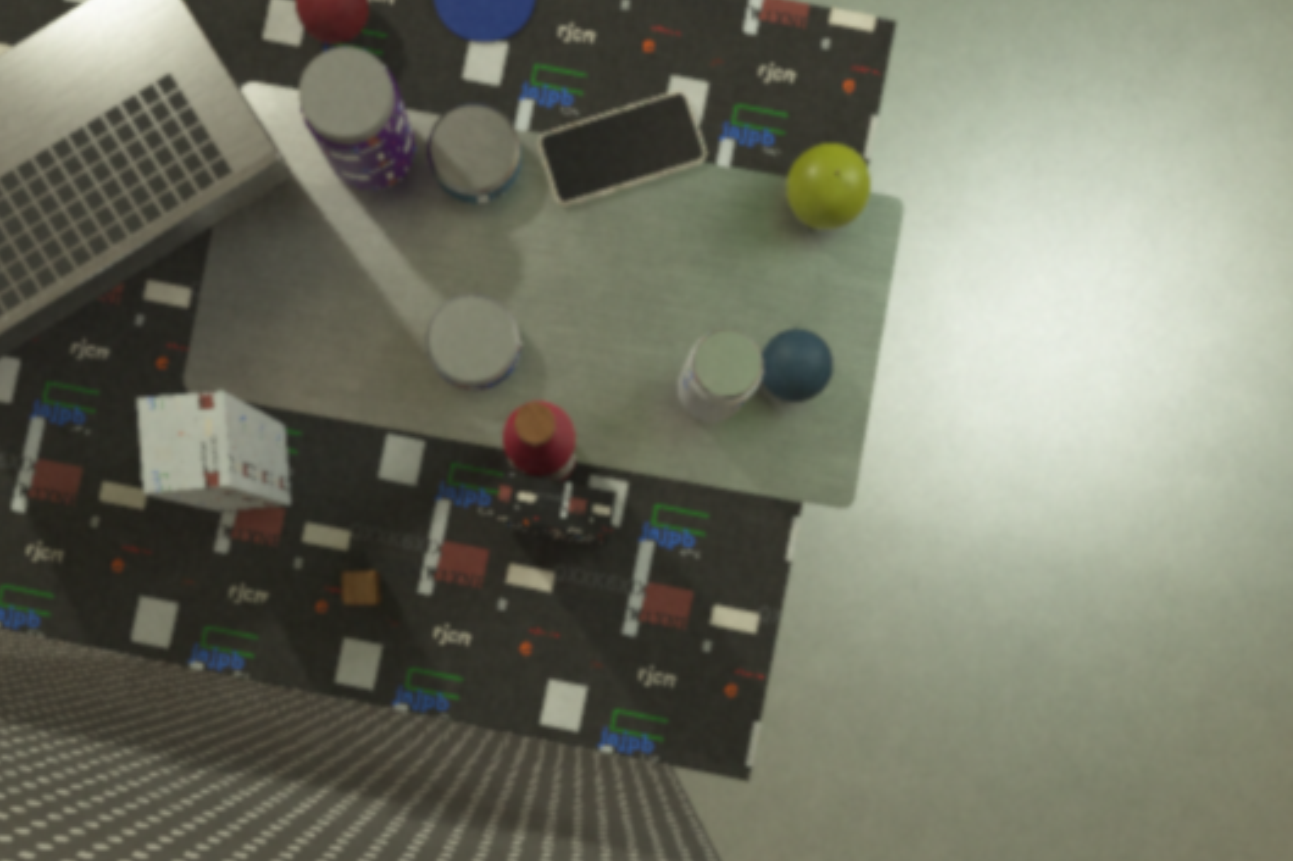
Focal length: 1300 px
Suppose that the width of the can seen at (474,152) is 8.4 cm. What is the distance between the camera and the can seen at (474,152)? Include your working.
Real span ≈ 8.4 cm, as given
Endpoints: (428, 152), (520, 152)
Apparent span = 520 − 428 = 92 px
Distance from the camera = focal length × real span ÷ apparent span = 1300 × 8.4 ÷ 92 = 118.7 cm
